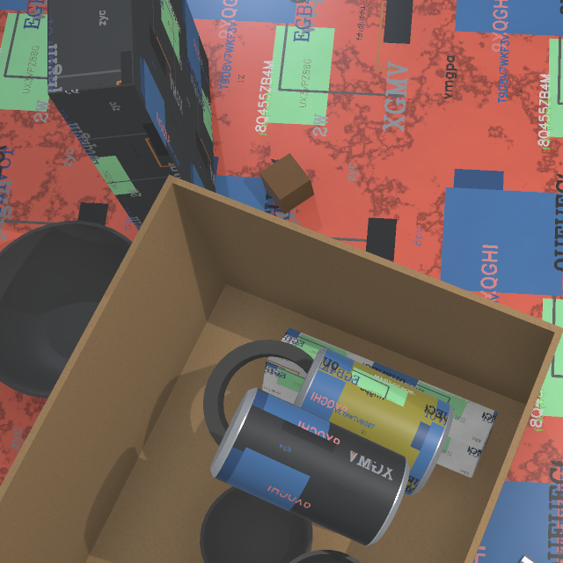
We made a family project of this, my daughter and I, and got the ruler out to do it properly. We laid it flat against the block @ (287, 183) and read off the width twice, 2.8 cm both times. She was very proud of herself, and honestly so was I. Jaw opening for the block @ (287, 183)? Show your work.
Real size: about 2.8 cm (as stated)
Answer: 2.8 cm
